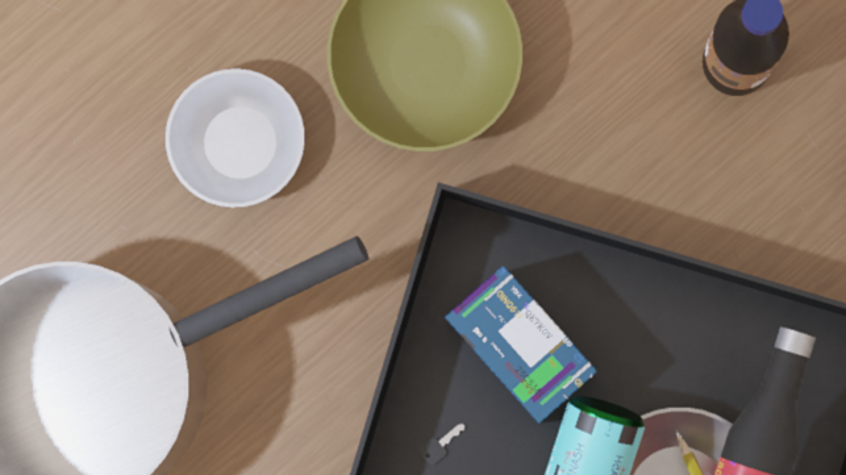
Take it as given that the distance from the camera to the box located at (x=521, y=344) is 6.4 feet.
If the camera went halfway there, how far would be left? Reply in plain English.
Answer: That would be 3.2 feet.
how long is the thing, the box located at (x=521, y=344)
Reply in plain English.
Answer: It's 0.4 feet long.
